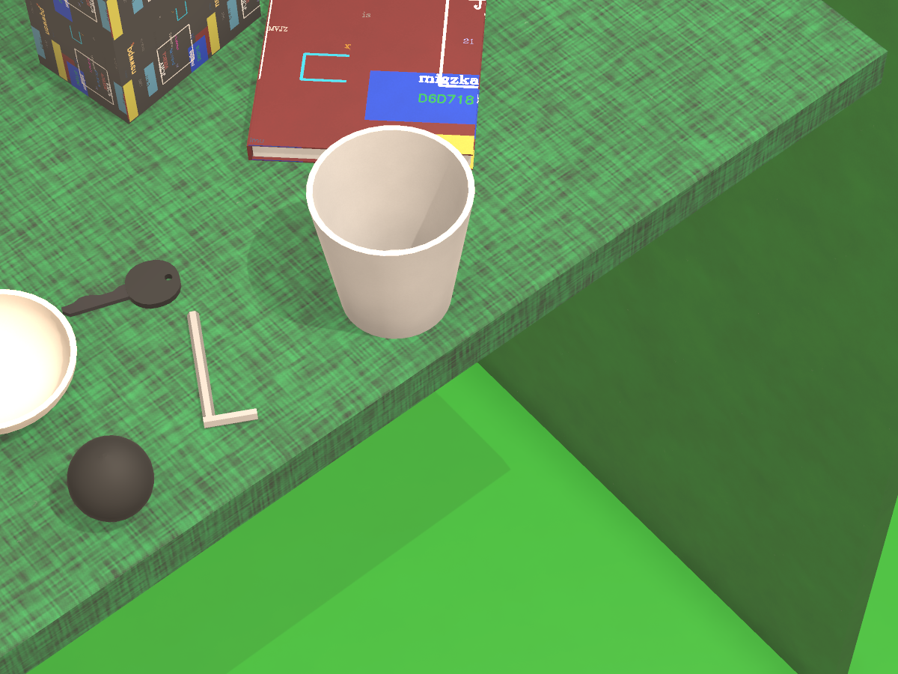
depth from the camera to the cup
about 111.4 centimetres

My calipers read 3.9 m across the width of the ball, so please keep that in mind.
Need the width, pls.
That 3.9 m doesn't fit this picture. I'd estimate 3.9 centimetres.

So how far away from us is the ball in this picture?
about 101.6 centimetres

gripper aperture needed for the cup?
about 7.3 centimetres

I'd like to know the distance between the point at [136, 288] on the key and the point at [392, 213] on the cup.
about 13.3 centimetres

